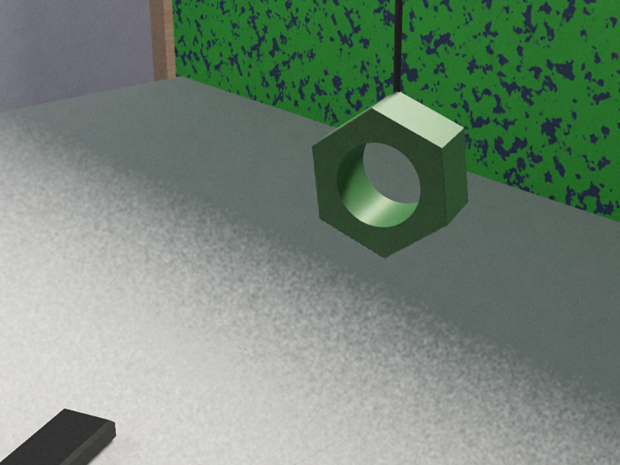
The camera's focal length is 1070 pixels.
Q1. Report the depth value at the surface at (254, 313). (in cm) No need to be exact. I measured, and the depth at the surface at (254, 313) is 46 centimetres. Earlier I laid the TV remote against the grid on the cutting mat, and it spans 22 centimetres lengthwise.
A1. 46

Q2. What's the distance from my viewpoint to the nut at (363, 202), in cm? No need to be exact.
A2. 23

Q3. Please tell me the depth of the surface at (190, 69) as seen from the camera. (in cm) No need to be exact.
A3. 83

